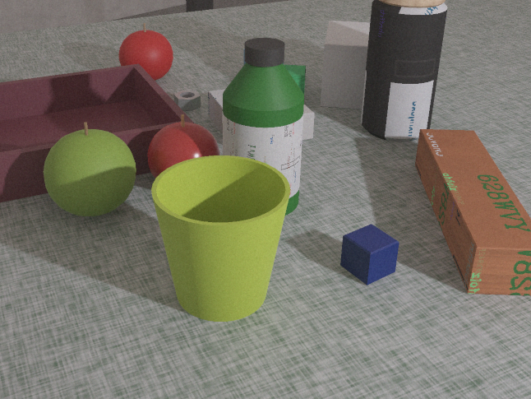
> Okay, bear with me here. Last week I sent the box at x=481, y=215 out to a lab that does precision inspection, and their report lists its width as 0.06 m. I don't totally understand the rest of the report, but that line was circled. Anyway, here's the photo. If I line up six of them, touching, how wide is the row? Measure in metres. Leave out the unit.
0.36
